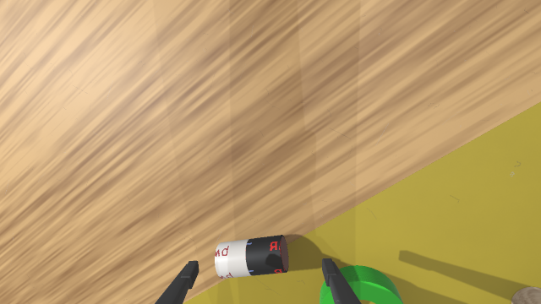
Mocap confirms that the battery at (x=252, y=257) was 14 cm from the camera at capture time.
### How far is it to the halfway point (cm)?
7 cm

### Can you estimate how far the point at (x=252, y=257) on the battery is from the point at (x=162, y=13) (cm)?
14.4 cm

